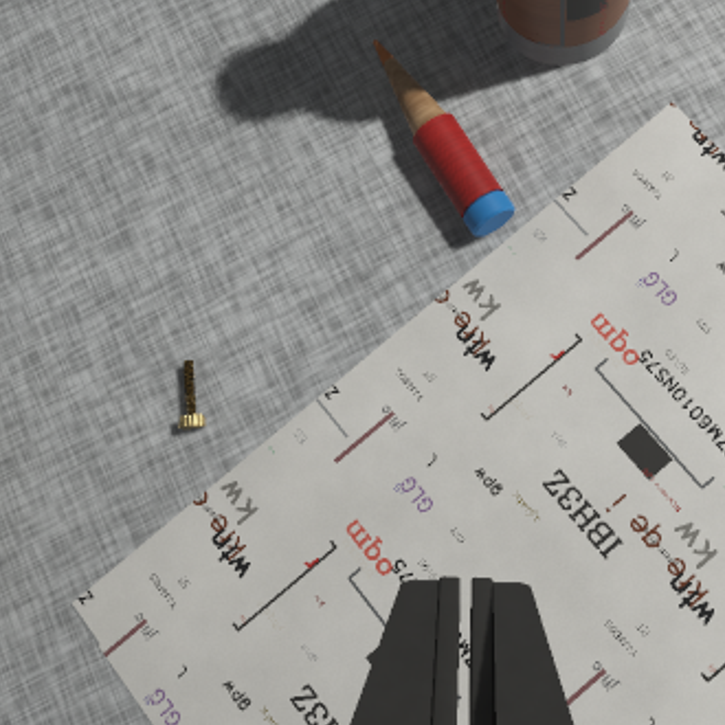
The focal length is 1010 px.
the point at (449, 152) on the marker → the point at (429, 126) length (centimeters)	1.3
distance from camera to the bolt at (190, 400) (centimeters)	38.6
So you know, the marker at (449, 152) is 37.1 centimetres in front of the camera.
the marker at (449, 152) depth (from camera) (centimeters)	37.1
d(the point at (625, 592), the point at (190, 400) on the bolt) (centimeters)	17.4
